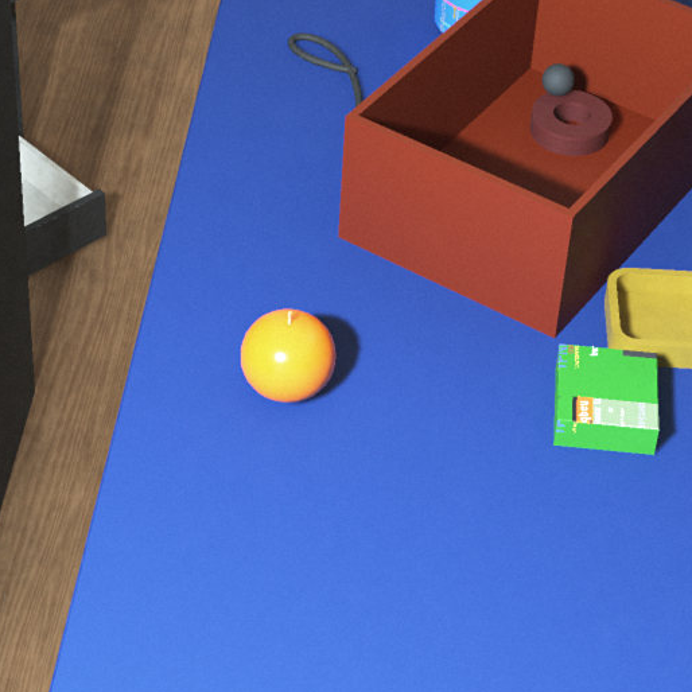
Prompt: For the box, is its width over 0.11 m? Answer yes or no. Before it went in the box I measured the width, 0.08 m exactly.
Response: No.

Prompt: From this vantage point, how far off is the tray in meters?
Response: 1.82 m.

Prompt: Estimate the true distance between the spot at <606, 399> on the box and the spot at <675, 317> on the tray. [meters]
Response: 0.15 m.

